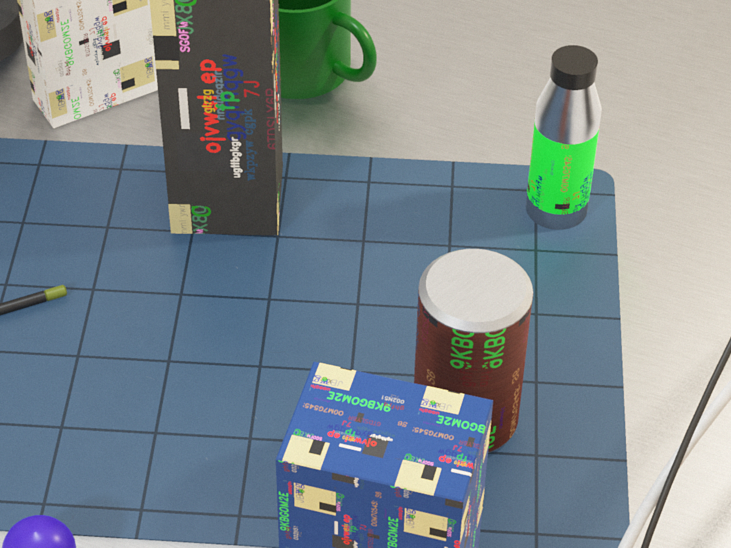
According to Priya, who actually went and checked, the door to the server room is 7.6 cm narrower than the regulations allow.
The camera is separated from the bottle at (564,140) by 119 cm.
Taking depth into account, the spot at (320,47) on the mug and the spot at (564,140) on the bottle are 22 cm apart.
